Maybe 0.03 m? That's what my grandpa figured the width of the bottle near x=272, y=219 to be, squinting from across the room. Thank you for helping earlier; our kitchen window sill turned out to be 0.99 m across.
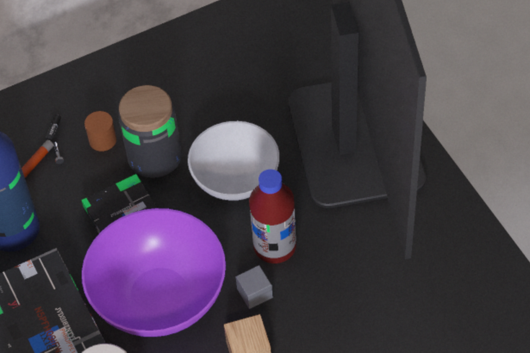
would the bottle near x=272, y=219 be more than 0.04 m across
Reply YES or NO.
YES
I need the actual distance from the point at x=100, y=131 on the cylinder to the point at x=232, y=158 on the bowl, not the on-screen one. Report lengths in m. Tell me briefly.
About 0.2 m, straight-line.
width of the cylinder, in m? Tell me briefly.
I'd say 0.04 m.
